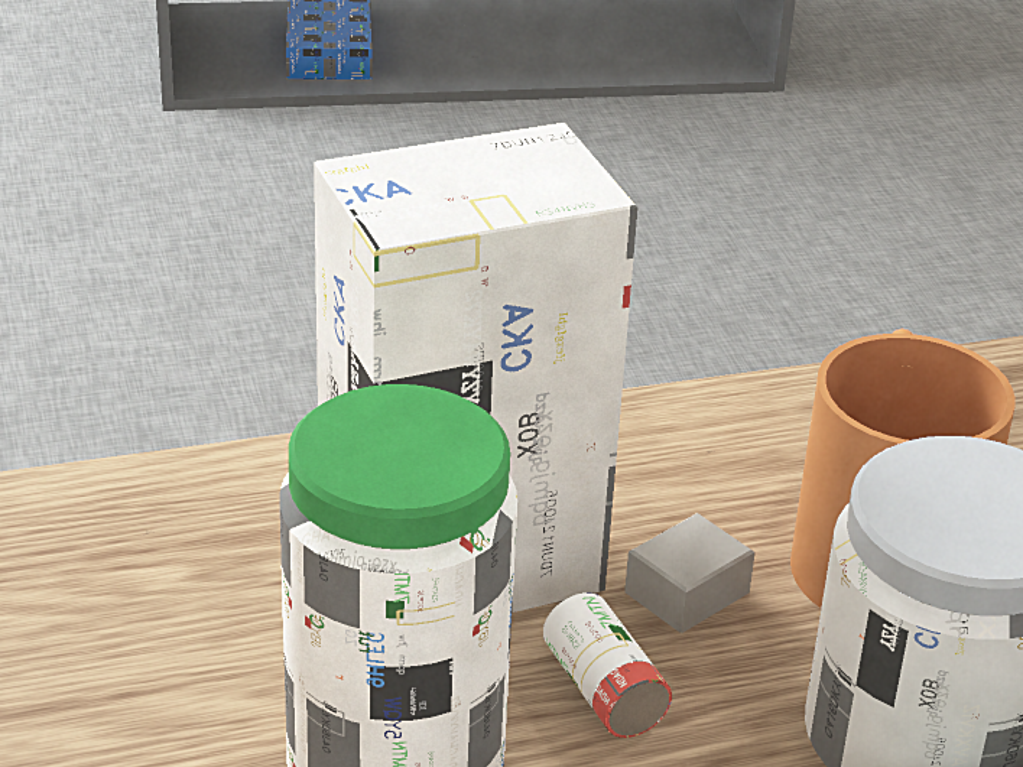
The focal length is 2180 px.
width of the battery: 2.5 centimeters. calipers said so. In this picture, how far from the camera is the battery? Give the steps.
Physical size ≈ 2.5 cm (given)
Edges: (578, 685), (636, 643)
Size in the image = √((636 − 578)² + (685 − 643)²) = 72 px
Distance = focal length × physical size ÷ size in the image = 2180 × 2.5 ÷ 72 = 75.7 cm
